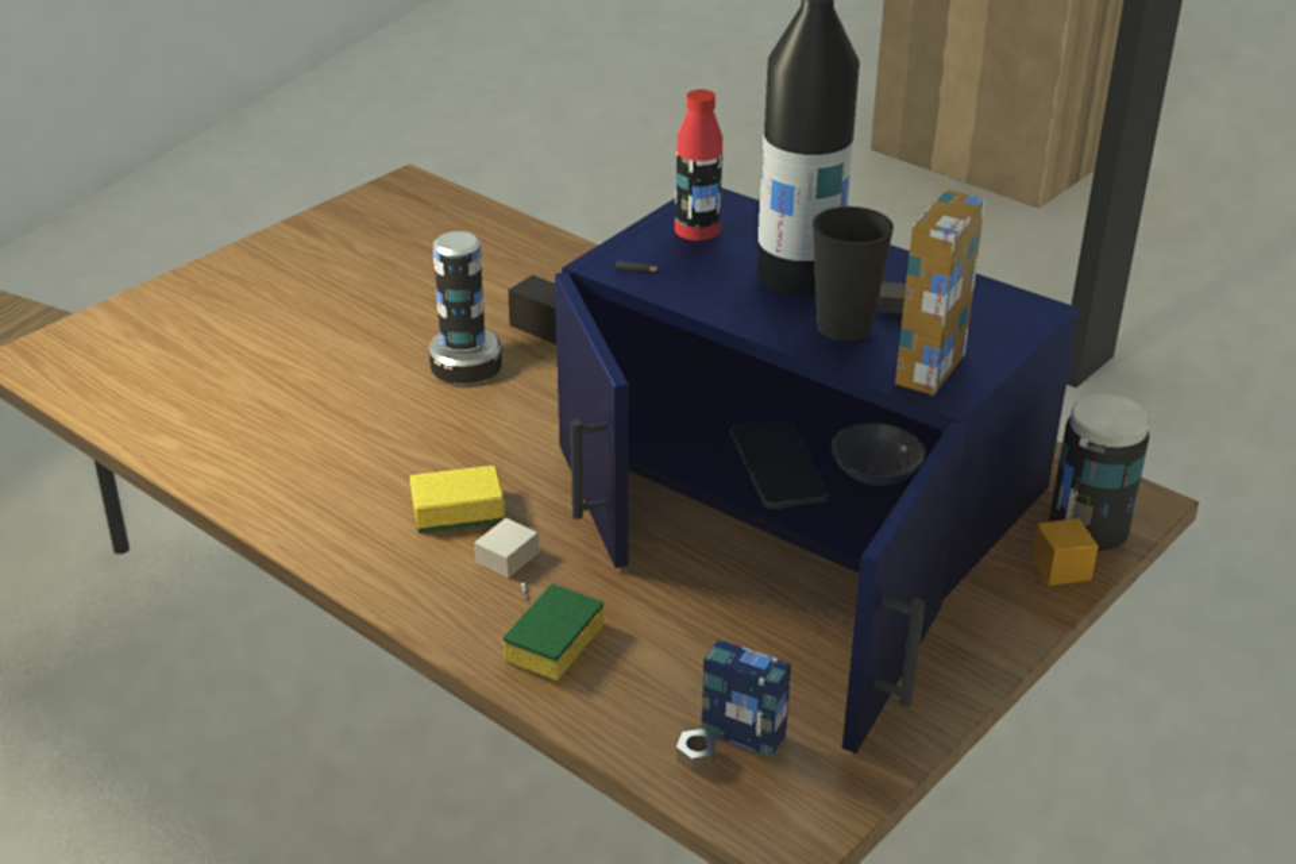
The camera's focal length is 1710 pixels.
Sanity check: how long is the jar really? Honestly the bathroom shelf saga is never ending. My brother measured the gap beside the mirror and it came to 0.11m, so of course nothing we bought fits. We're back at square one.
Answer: Approx. 0.14m.
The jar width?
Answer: Approx. 0.08m.
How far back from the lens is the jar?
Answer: Approx. 1.68m.
